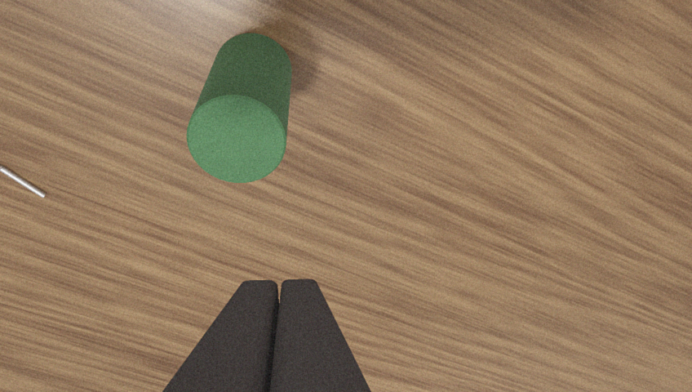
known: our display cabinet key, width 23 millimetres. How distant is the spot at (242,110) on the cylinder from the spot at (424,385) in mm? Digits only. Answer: 274
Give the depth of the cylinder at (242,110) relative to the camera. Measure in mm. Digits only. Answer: 208
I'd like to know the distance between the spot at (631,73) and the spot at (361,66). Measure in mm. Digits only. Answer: 135
